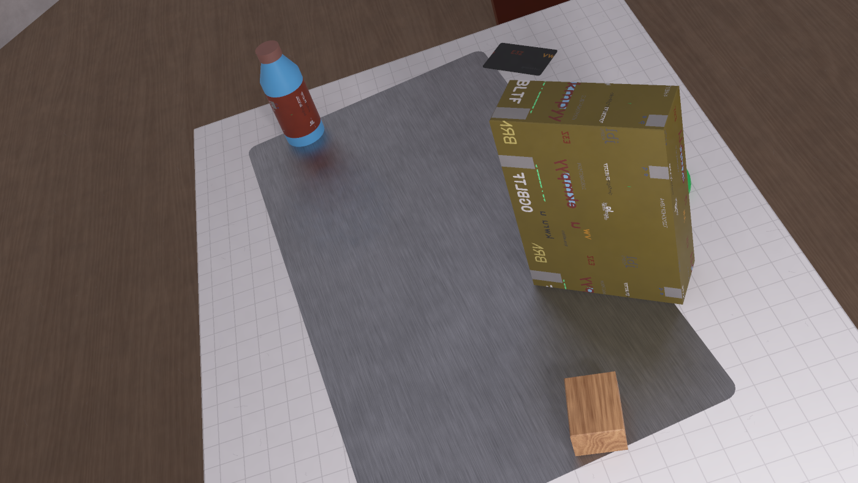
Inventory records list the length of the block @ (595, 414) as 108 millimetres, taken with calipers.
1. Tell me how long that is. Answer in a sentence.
No need to estimate: it's 108 millimetres.
